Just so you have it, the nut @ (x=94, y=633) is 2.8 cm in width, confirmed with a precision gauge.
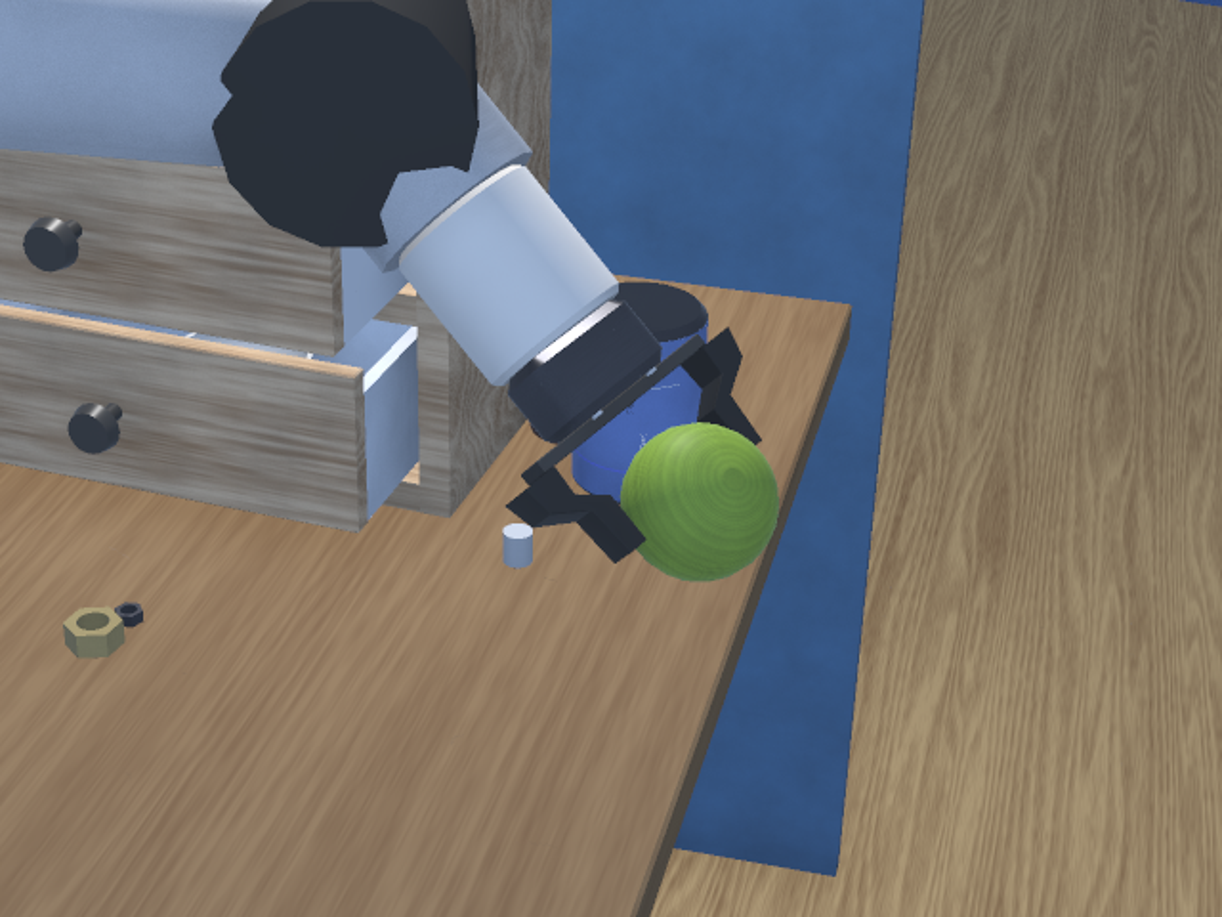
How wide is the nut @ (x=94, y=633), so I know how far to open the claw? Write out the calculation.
Actual size = 2.8 cm (your figure)
No estimate is needed, so the answer is 2.8 cm.
